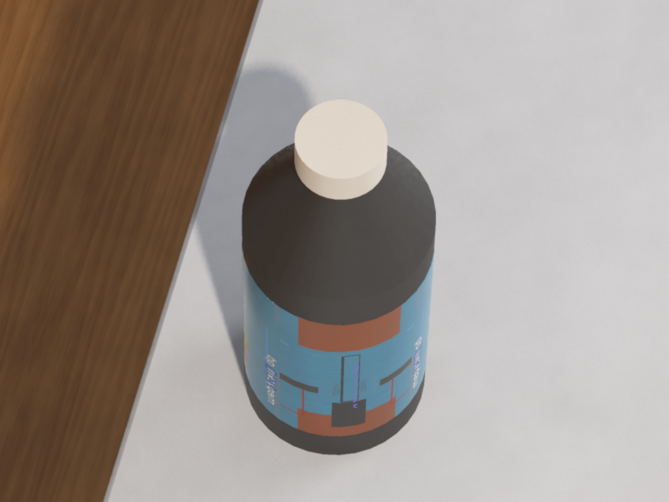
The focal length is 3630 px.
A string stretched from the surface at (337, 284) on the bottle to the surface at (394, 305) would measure 2.7 centimeters.
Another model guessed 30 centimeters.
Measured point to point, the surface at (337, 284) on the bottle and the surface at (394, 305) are 2.7 centimeters apart.
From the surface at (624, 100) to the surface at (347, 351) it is 20 centimeters.
